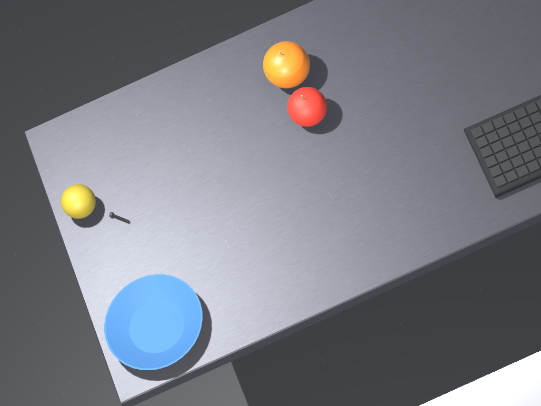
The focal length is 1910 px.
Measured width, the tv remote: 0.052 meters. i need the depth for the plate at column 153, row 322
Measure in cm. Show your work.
Actual size ≈ 16.0 cm
Endpoints: (117, 358), (189, 286)
Apparent size = √((189 − 117)² + (358 − 286)²) = 102 px
Distance from the camera = focal length × actual size / apparent size = 1910 × 16.0 / 102 = 299.6 cm
